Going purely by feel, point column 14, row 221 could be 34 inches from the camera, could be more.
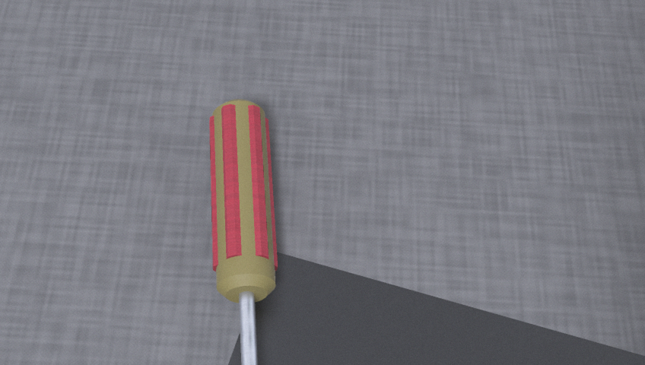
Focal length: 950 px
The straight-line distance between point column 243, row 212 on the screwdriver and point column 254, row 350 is 2 inches.
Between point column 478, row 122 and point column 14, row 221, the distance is 7 inches.
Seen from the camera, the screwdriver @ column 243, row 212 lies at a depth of 13 inches.
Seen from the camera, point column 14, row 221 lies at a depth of 14 inches.
